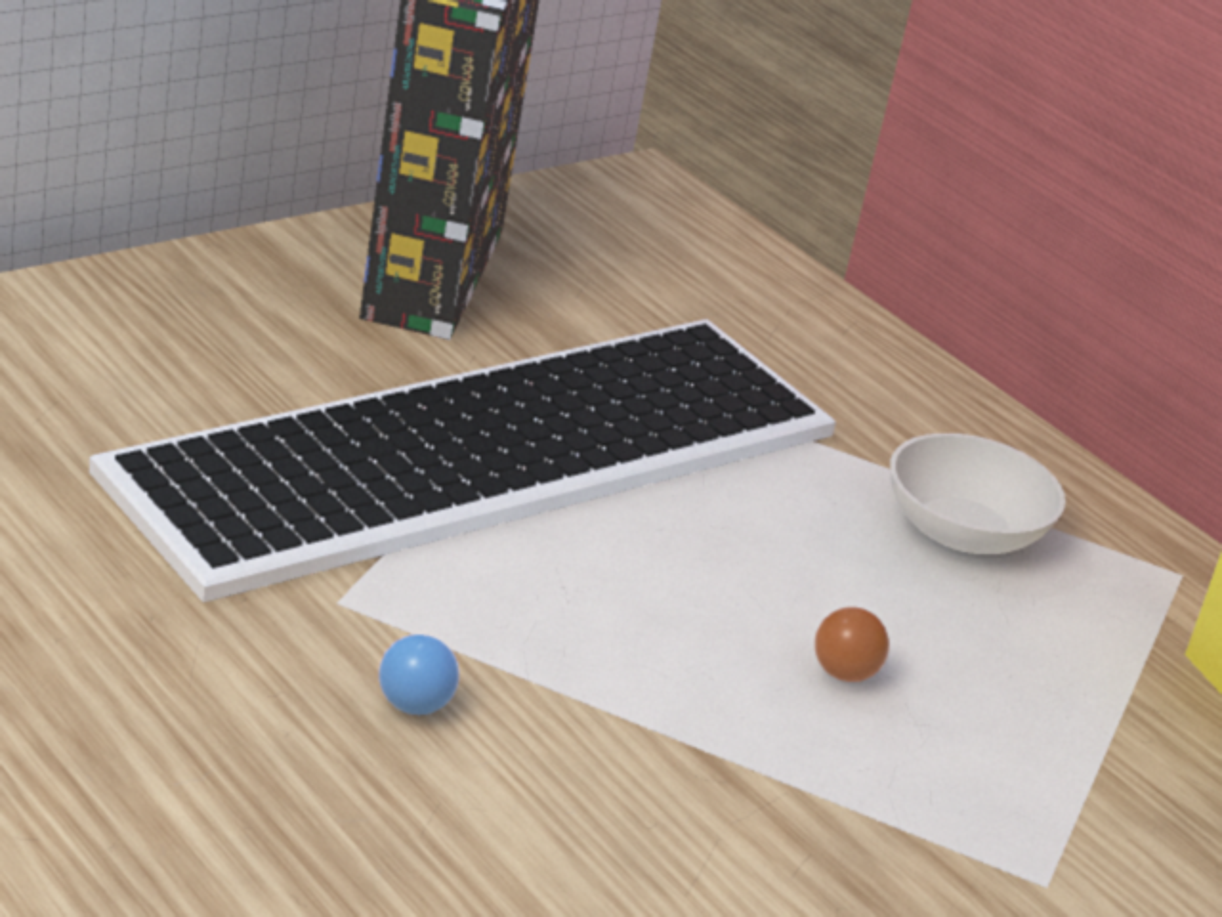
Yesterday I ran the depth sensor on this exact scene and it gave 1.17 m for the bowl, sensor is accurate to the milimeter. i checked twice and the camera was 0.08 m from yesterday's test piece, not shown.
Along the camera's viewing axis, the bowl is 1.17 m out.
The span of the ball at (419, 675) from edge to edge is 0.03 m.
